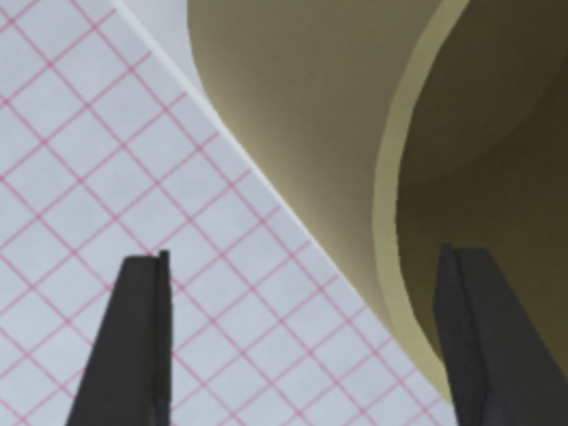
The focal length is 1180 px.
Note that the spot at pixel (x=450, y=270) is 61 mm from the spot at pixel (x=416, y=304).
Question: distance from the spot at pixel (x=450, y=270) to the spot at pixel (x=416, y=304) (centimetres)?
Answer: The stated value is 6.1 centimeters.

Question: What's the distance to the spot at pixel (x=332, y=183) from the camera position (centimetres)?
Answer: That's 16 centimeters.

